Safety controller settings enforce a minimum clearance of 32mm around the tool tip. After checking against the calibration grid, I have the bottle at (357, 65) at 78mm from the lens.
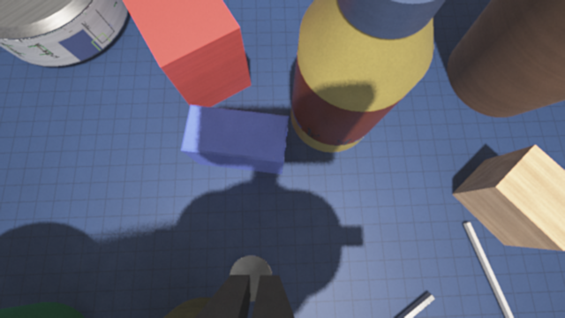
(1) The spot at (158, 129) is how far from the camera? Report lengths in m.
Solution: 0.15 metres
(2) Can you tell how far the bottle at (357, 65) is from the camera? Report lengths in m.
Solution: 0.078 metres
